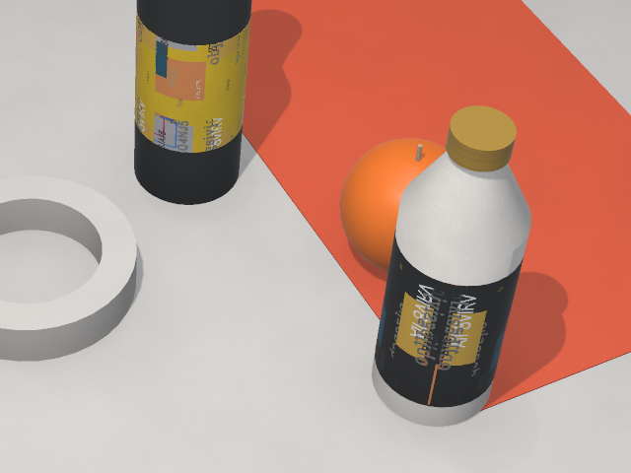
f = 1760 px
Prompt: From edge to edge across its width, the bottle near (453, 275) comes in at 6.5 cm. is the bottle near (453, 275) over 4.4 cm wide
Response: yes

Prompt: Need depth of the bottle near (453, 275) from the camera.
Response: around 86.4 cm

